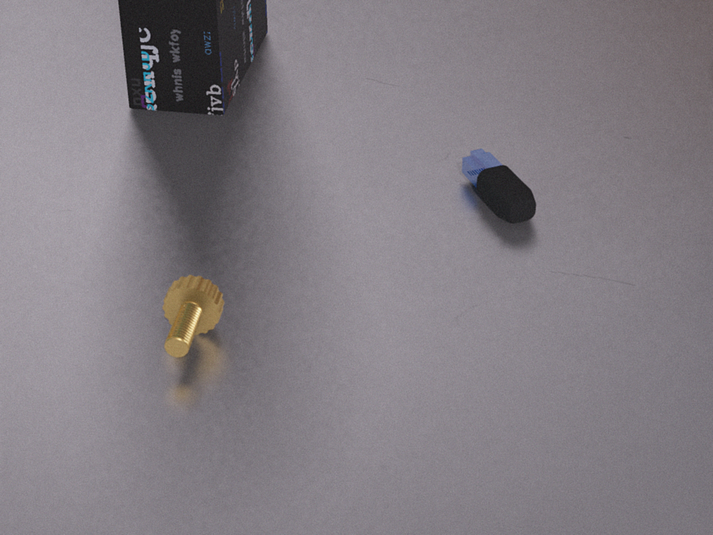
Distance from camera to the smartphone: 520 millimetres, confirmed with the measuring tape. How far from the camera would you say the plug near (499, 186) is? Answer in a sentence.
The camera sees the plug near (499, 186) at a depth of 534 millimetres.
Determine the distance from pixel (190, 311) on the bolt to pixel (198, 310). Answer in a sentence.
The distance from pixel (190, 311) on the bolt to pixel (198, 310) is 4 millimetres.
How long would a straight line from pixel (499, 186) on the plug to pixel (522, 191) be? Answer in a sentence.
In the real scene, pixel (499, 186) on the plug and pixel (522, 191) are separated by 9 millimetres, point to point.
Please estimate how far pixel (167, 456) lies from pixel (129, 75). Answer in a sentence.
From pixel (167, 456) to pixel (129, 75) it is 226 millimetres.
